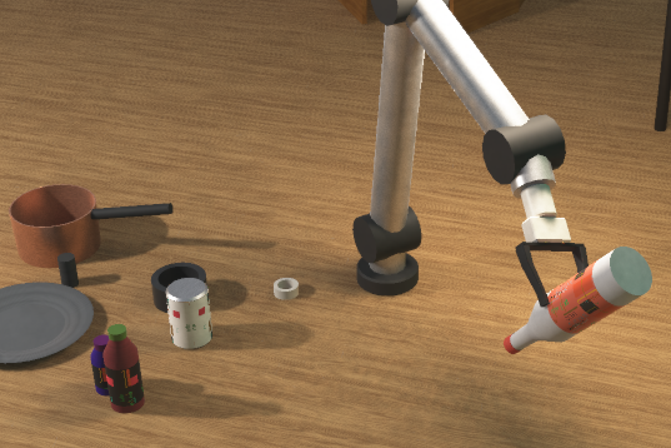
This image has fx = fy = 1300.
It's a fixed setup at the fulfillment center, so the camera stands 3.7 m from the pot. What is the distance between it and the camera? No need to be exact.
3.7 m

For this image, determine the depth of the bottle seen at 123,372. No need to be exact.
roughly 2.9 m

